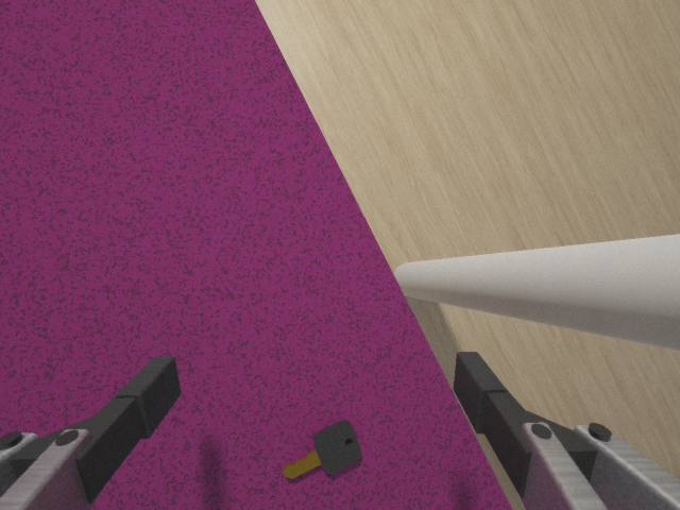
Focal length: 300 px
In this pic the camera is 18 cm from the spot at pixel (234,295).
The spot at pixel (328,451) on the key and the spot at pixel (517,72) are 134.3 cm apart.
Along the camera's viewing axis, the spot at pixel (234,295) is 18 cm out.
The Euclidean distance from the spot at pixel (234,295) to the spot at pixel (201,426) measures 7.6 cm.
